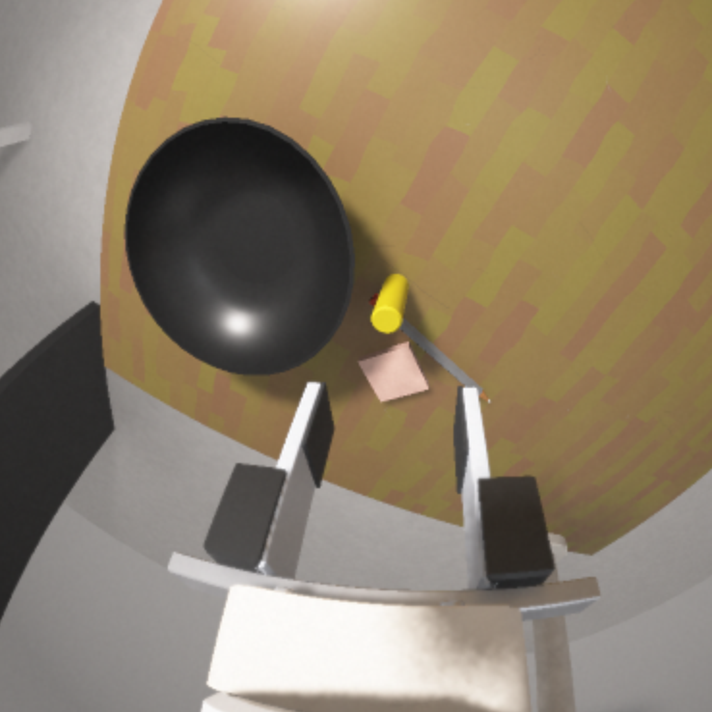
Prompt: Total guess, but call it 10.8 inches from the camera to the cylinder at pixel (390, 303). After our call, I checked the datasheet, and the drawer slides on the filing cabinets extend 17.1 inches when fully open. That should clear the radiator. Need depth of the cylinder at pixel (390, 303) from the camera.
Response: The cylinder at pixel (390, 303) has a depth from the camera of 8.8 inches.

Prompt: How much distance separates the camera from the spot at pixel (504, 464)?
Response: Measured from the camera, the spot at pixel (504, 464) is 14.2 inches away.

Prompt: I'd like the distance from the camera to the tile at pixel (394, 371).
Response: The tile at pixel (394, 371) is at a depth of 12.1 inches.

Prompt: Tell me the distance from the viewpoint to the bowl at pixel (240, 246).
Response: Along the camera's viewing axis, the bowl at pixel (240, 246) is 10.8 inches out.

